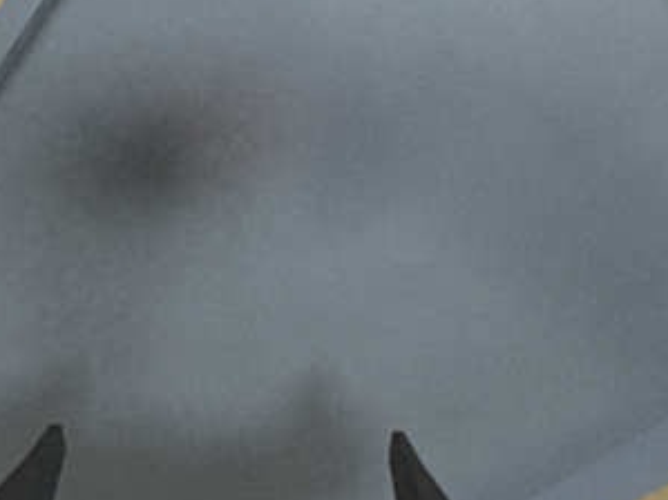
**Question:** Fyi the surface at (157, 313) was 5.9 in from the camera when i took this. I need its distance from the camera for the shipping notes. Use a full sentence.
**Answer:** Along the camera's viewing axis, the surface at (157, 313) is 5.9 in out.

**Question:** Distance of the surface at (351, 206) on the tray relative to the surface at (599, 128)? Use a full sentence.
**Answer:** The vector from the surface at (351, 206) on the tray to the surface at (599, 128) has a length of 2 in.

